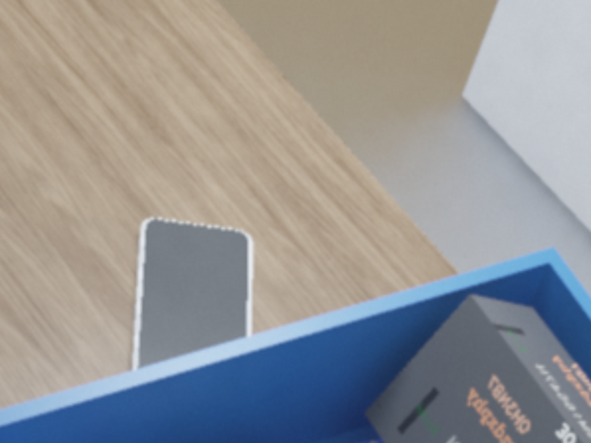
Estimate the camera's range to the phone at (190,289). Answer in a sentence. The depth of the phone at (190,289) is 1.249m.
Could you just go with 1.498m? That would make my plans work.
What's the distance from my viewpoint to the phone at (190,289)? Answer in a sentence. The phone at (190,289) has a depth from the camera of 1.249m.
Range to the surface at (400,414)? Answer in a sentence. The distance from the camera to the surface at (400,414) is 1.14m.
